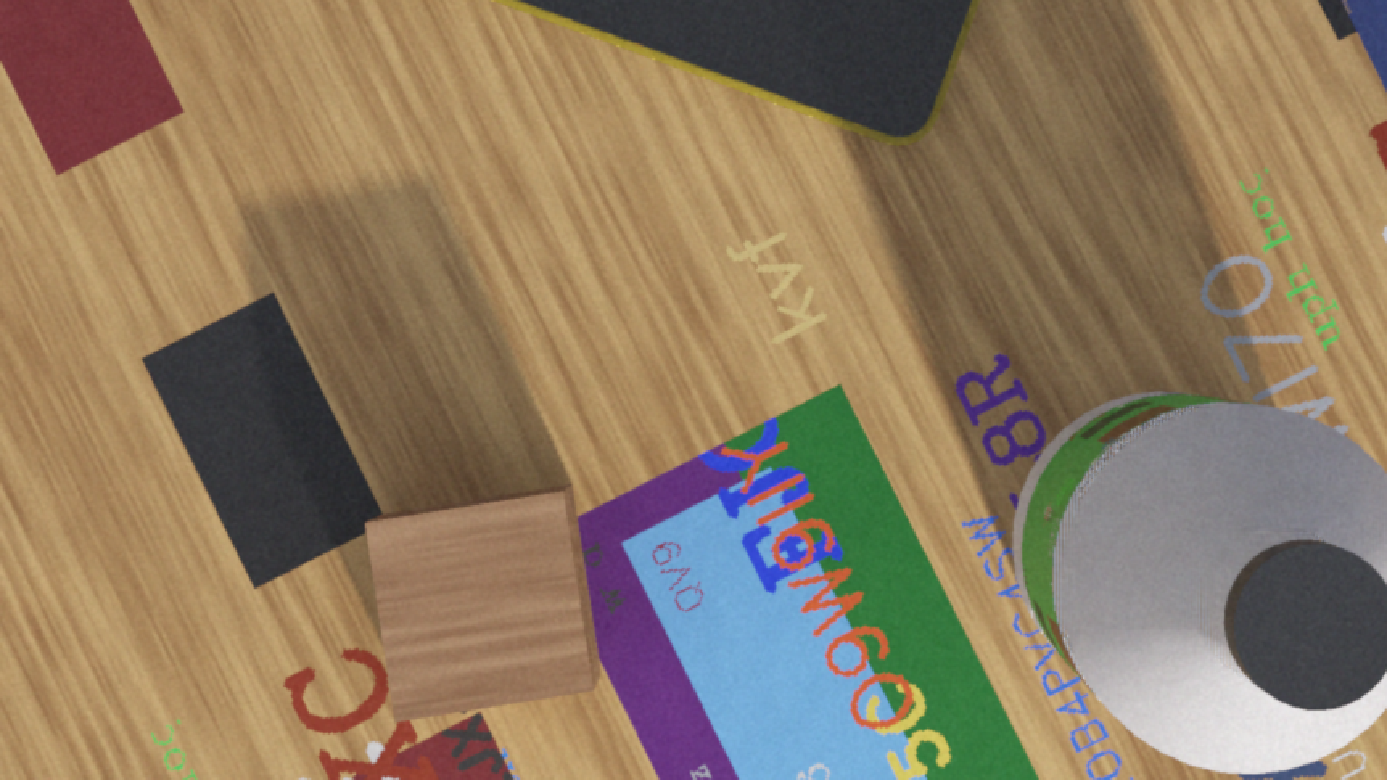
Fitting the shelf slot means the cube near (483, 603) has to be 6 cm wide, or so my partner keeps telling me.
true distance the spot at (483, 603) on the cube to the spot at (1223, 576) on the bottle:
27 cm
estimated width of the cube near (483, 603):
5 cm
